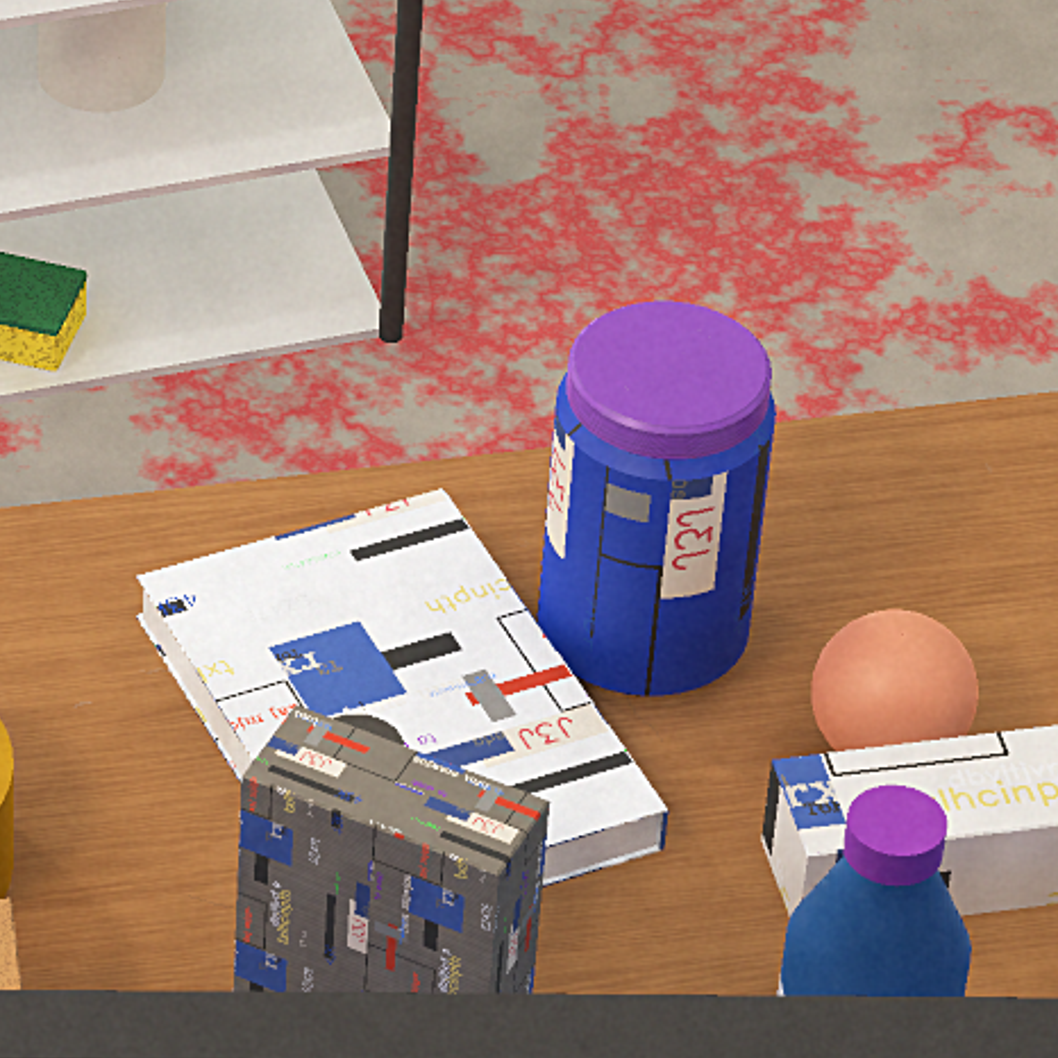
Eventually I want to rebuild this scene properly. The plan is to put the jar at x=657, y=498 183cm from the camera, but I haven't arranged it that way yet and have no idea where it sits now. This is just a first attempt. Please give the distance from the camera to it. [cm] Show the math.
True size ≈ 7.3 cm
Edge pixels: (550, 485), (764, 511)
Size in pixels = √((764 - 550)² + (511 - 485)²) = 216 px
Focal length ≈ 5750 px
Depth = focal length · true size / size in pixels = 5750 · 7.3 / 216 = 194.3 cm
